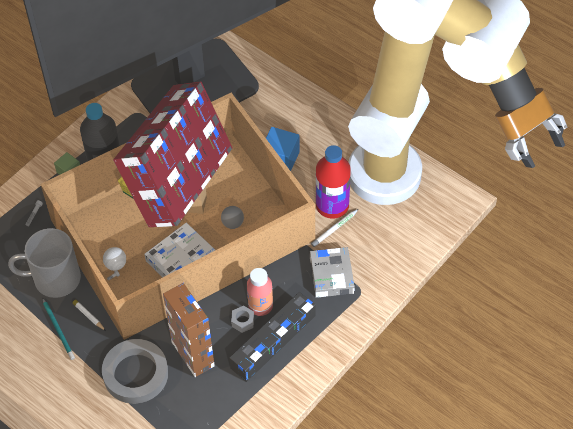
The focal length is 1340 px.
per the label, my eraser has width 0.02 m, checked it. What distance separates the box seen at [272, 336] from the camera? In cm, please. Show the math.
Real size ≈ 5.0 cm
Opposite edges: (263, 326), (282, 346)
Size in the image = √((282 - 263)² + (346 - 326)²) = 28 px
Depth = focal length × real size / size in the image = 1340 × 5.0 / 28 = 239.3 cm
